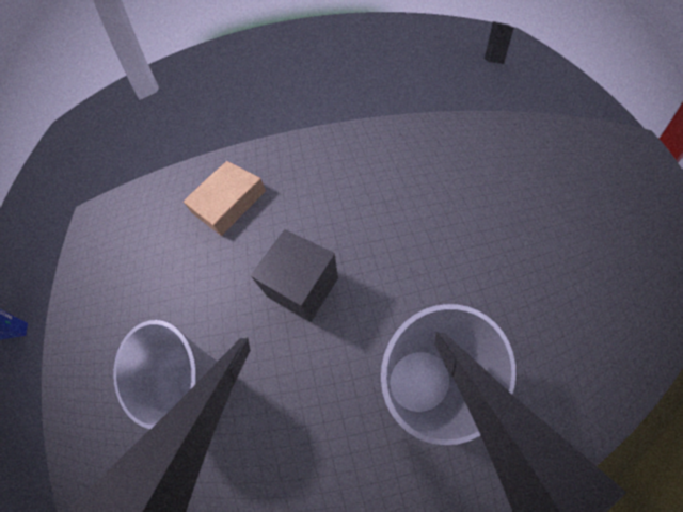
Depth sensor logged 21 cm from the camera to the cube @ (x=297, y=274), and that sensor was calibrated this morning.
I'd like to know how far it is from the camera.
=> 21 cm.
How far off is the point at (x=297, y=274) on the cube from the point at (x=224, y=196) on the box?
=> 14.6 cm.
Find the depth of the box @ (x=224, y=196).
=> 28.7 cm.
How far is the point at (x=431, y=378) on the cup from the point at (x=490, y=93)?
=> 237 cm.
